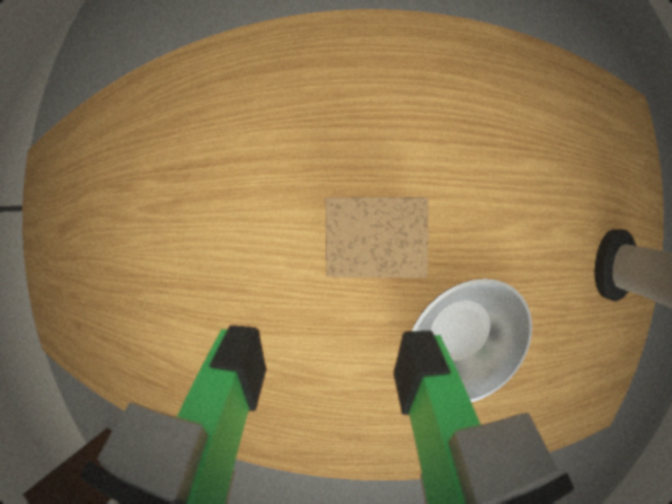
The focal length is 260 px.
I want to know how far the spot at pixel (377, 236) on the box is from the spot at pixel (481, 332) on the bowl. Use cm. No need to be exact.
16
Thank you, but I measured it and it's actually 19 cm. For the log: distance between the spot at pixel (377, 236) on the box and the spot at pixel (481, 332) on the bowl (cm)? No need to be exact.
19
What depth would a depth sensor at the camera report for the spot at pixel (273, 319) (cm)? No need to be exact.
30
